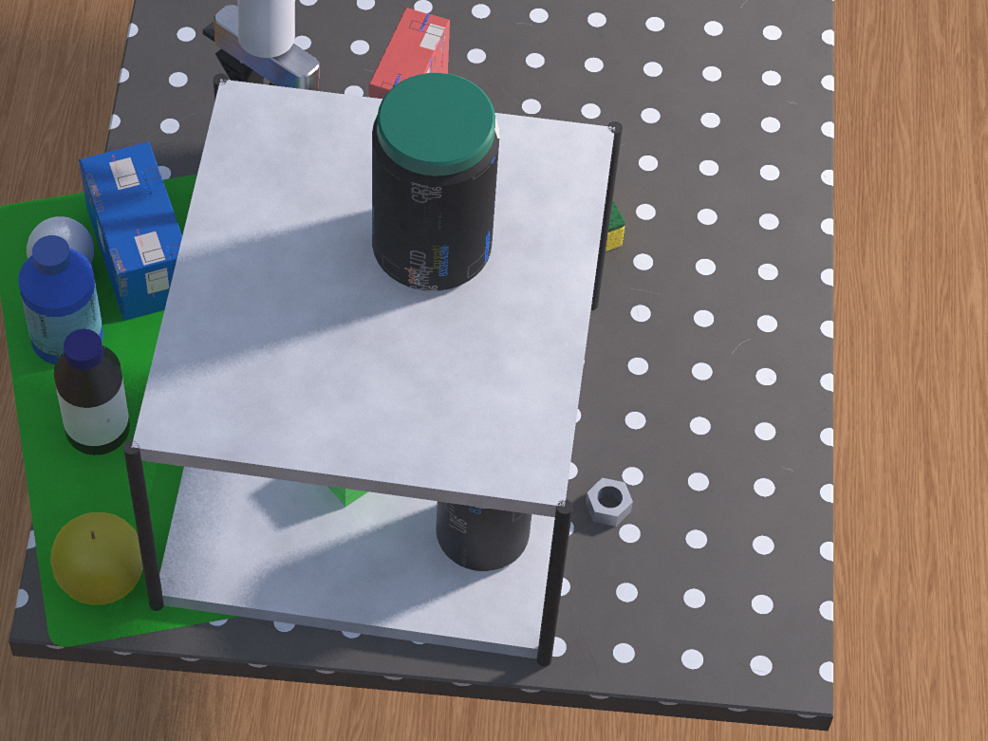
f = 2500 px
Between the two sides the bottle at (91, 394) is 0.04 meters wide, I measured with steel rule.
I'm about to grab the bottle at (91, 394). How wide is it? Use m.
0.04 meters
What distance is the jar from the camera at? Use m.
Depth: 1.31 meters.
